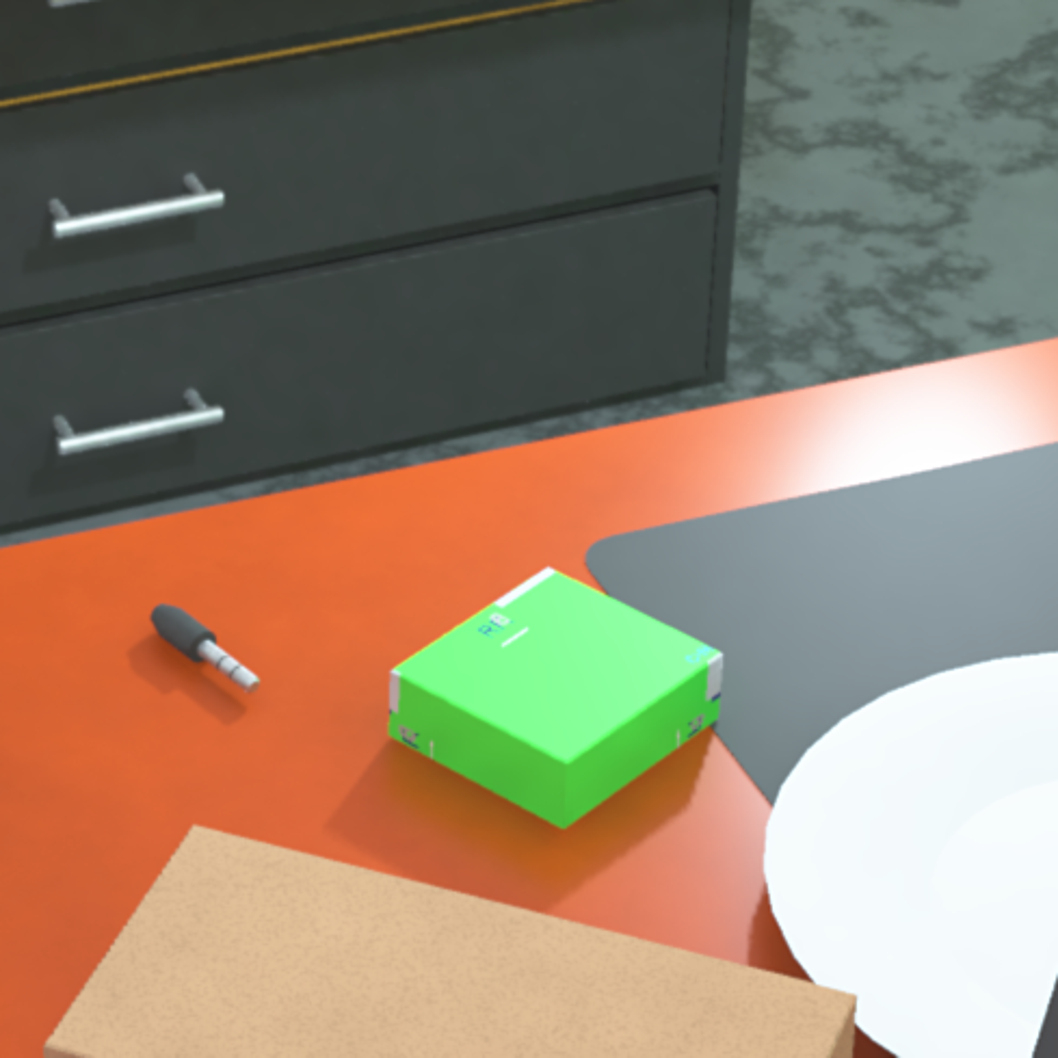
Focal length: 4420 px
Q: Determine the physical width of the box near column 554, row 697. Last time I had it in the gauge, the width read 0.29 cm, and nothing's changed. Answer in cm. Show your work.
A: 0.29 cm can't be right, so I'll go by the picture.
Distance ≈ 153.0 cm
Edges: (446, 636), (667, 754)
Size in pixels = sqrt((667 - 446)^2 + (754 - 636)^2) = 251 px
True size = distance * size in pixels / focal length = 153.0 * 251 / 4420 = 8.7 cm
